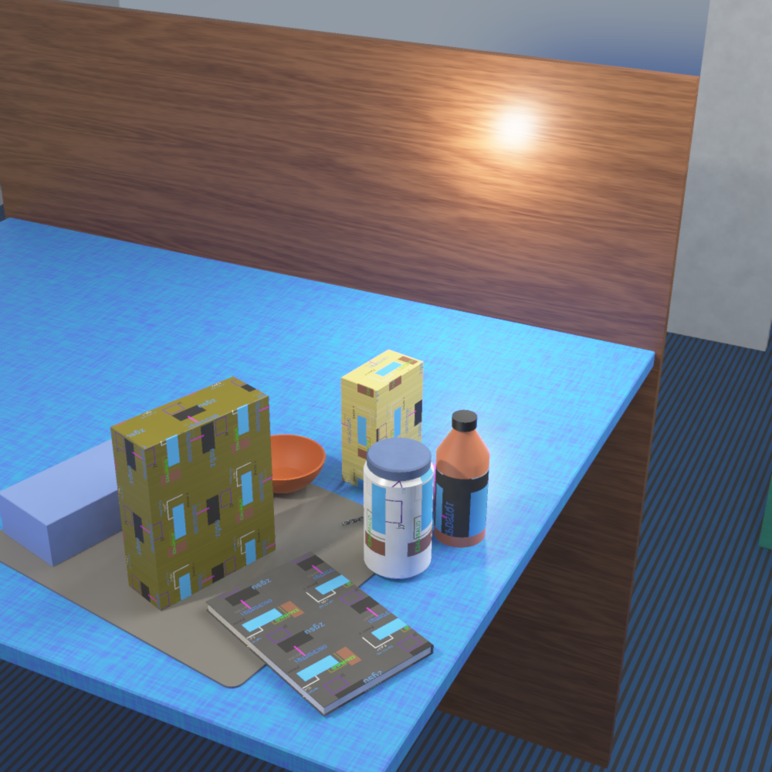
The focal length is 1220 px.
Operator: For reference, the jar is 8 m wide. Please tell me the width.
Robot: About 8 cm, going by the photo. Is 8 m a typo?
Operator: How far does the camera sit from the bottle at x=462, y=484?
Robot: about 143 cm
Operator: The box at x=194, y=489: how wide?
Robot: about 18 cm
